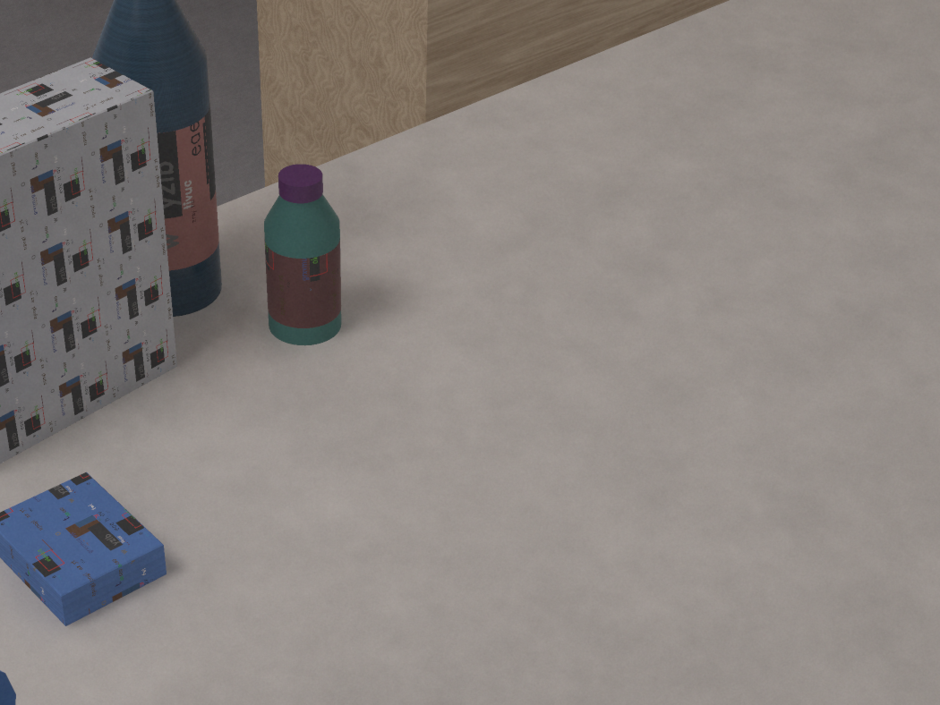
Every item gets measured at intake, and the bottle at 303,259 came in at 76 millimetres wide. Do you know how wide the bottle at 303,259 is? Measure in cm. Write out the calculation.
Physical span = 7.6 cm, as given
There's nothing to calculate: the width is 7.6 cm.
